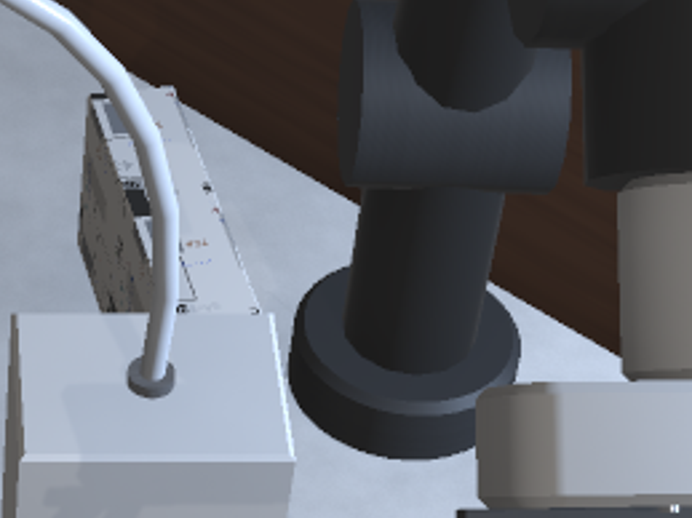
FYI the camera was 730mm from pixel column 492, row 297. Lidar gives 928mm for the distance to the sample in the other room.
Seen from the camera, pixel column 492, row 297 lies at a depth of 730mm.
